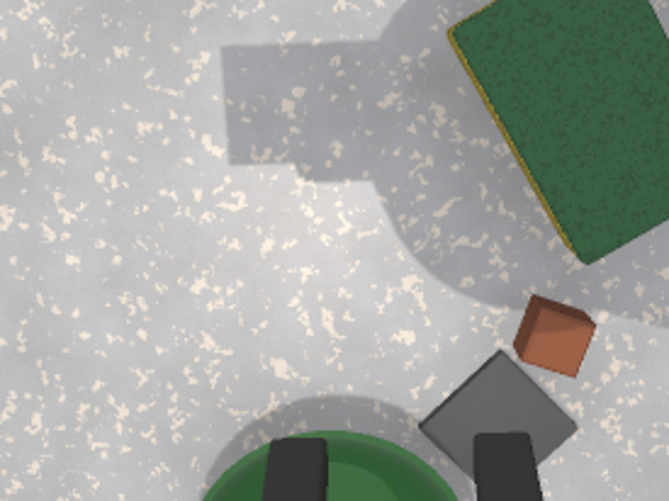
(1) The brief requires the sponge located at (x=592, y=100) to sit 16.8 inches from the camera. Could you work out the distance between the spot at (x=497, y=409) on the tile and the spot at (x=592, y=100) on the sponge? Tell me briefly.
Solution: 5.2 inches
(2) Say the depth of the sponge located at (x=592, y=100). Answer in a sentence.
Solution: The depth is 12.7 inches.
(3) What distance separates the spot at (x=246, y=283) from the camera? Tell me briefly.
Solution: 14.6 inches.
